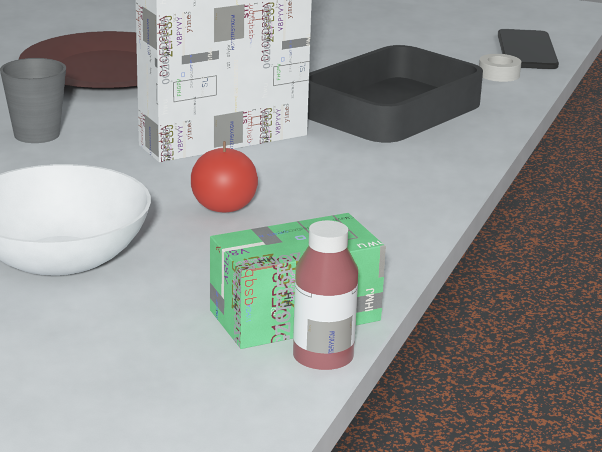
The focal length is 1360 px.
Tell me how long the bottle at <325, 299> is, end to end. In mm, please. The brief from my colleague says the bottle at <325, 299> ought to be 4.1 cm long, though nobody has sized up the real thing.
117 mm
